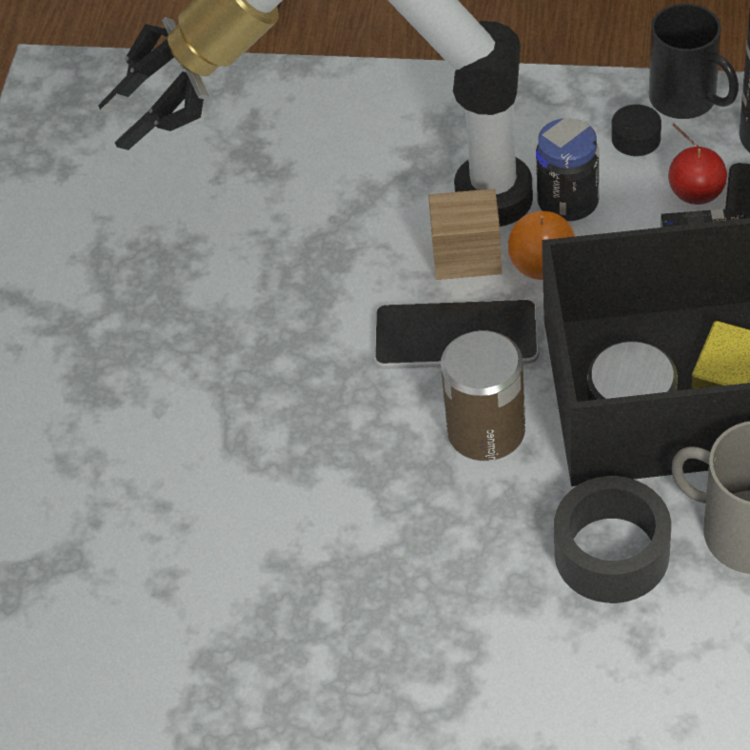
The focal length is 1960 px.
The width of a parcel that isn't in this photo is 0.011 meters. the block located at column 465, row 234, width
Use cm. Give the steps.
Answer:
Distance ~ 191.9 cm
Edge pixels: (432, 237), (499, 231)
Apparent size = sqrt((499 - 432)**2 + (237 - 231)**2) = 67 px
Actual size = distance * apparent size / focal length = 191.9 * 67 / 1960 = 6.6 cm
